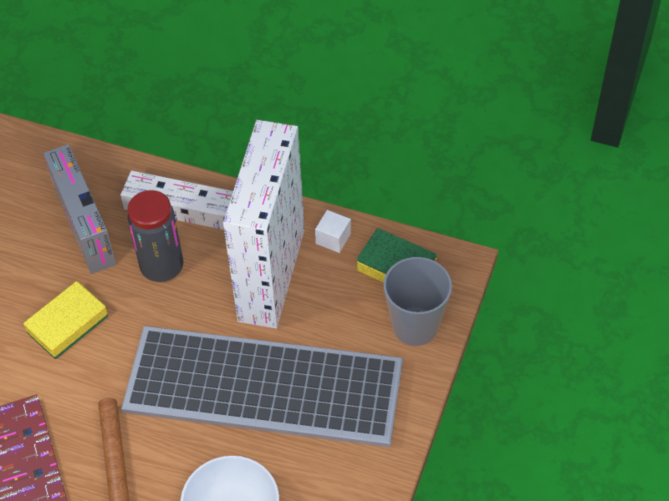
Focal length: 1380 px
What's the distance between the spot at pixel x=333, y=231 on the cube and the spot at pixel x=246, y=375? 0.25 m
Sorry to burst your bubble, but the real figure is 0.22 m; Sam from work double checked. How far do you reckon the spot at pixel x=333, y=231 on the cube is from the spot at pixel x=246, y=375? 0.22 m
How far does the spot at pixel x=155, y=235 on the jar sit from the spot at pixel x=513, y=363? 0.99 m
